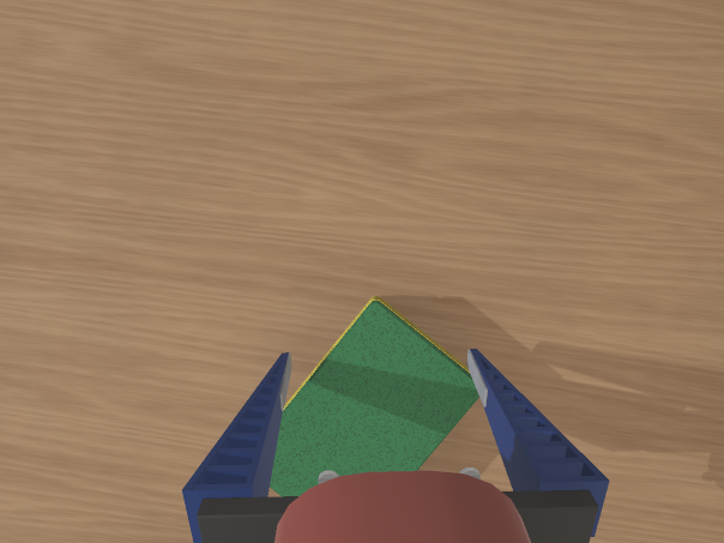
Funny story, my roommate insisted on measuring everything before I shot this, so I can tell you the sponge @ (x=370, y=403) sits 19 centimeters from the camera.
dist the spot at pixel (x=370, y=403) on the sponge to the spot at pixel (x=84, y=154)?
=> ~17.4 centimeters.
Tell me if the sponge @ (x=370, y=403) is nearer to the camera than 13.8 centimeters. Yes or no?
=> No.
